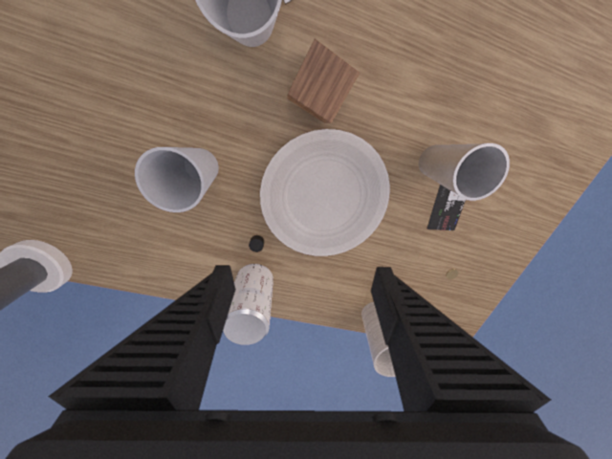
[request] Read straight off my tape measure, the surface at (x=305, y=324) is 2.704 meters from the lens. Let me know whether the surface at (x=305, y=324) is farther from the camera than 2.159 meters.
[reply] Yes
